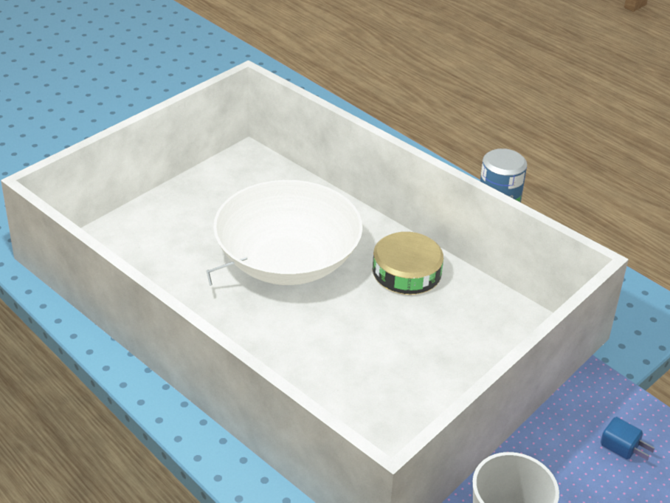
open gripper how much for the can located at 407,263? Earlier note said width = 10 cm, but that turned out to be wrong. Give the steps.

Distance from the camera: about 129.5 cm
Edges: (373, 262), (443, 262)
Size in pixels = 443 - 373 = 70 px
Focal length: about 1080 px
True size = distance from the camera * size in pixels / focal length = 129.5 * 70 / 1080 = 8.4 cm
